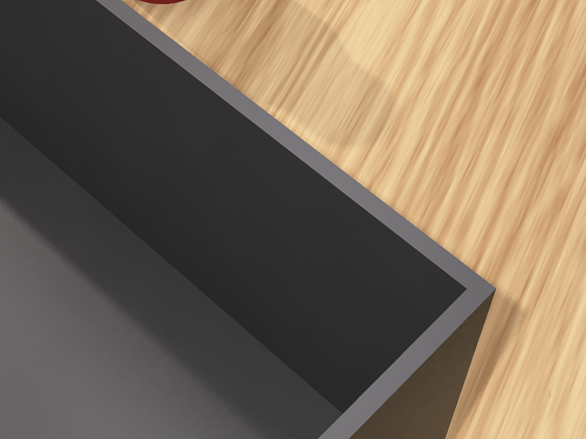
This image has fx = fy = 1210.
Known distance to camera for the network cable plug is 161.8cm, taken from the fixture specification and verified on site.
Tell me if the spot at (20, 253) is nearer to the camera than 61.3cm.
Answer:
yes
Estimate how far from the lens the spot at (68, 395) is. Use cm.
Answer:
about 38cm
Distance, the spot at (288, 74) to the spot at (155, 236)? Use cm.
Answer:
about 9.3cm
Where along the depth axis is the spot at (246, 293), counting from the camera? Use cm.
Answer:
about 37.2cm
